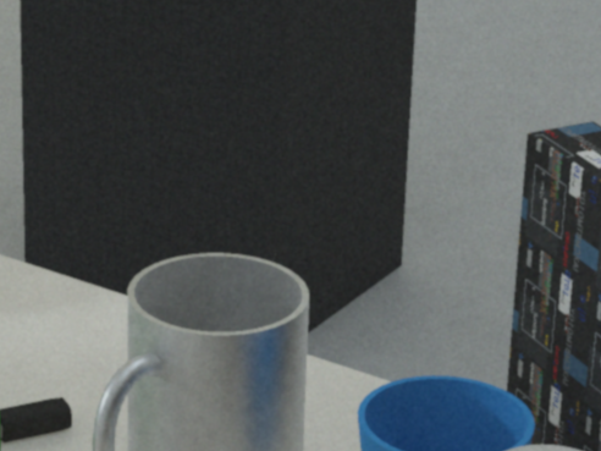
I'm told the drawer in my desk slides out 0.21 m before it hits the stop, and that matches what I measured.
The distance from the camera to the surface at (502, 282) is 3.122 m.
